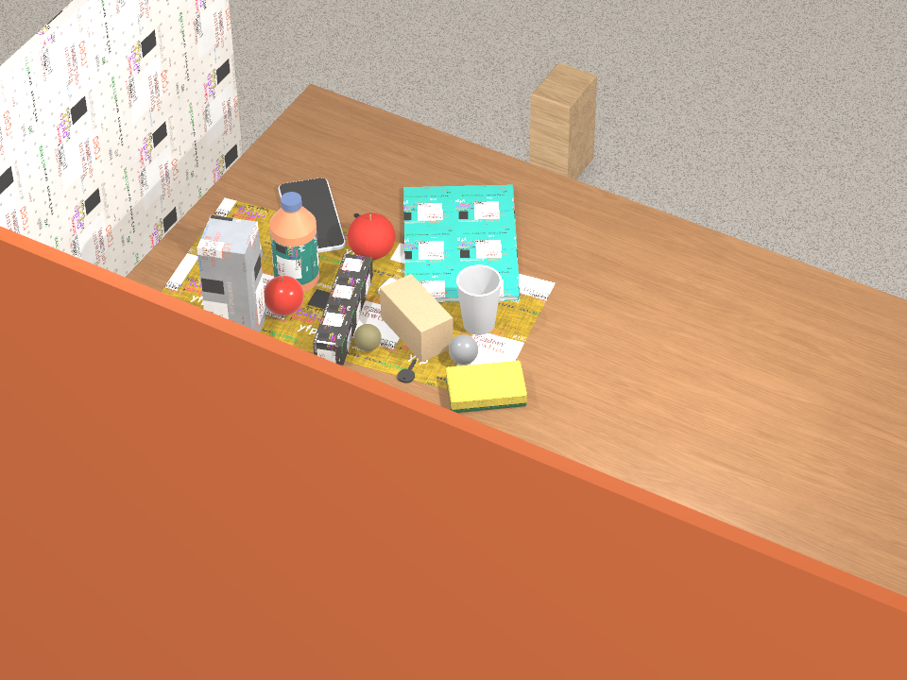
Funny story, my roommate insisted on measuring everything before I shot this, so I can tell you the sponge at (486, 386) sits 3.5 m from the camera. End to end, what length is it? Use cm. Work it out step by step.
Depth: about 350.0 cm, as given
Edges: (448, 390), (524, 383)
Size in the image = sqrt((524 - 448)^2 + (390 - 383)^2) = 76 px
Focal length: about 2450 px
Actual size = depth * size in the image / focal length = 350.0 * 76 / 2450 = 10.9 cm
